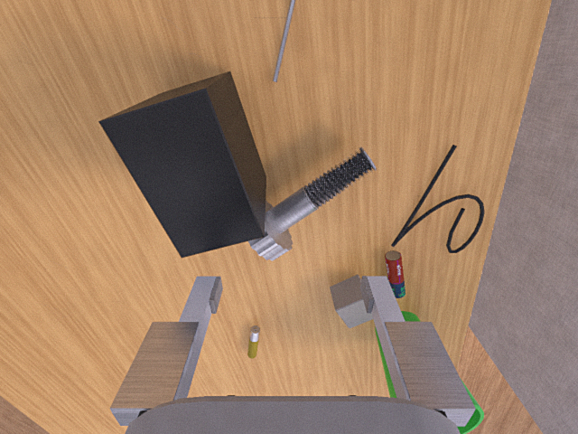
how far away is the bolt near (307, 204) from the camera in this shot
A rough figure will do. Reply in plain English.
Roughly 20 centimeters.
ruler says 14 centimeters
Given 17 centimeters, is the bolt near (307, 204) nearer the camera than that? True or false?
true
